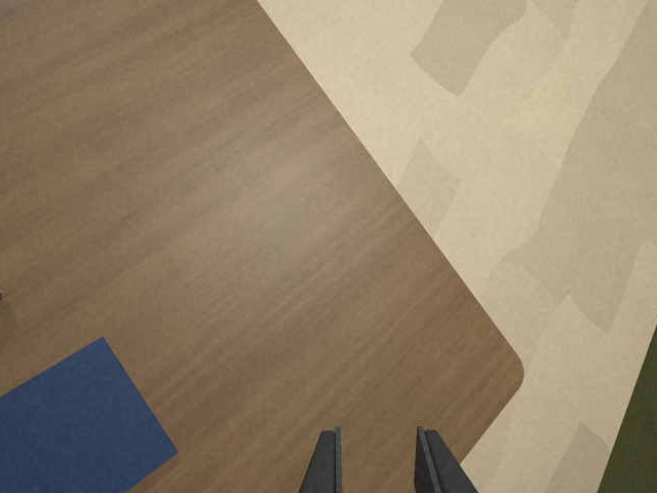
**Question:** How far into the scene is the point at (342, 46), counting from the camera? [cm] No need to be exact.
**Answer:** 25

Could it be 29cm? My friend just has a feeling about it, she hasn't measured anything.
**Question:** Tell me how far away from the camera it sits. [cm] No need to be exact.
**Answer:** 25

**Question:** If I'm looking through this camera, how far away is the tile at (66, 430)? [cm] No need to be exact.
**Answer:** 17

